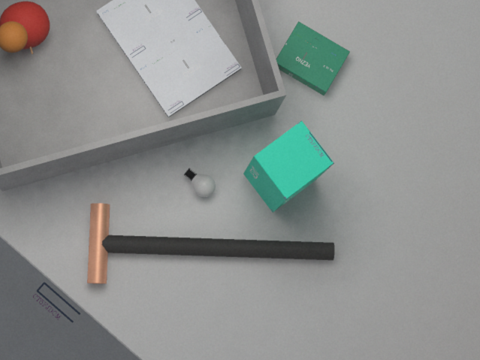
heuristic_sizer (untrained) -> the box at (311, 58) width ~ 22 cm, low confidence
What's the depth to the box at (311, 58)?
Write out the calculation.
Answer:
True size ≈ 8.4 cm
Opposite edges: (285, 43), (337, 73)
Size in pixels = √((337 - 285)² + (73 - 43)²) = 60 px
Focal length ≈ 1400 px
Depth = focal length · true size / size in pixels = 1400 · 8.4 / 60 = 196.0 cm
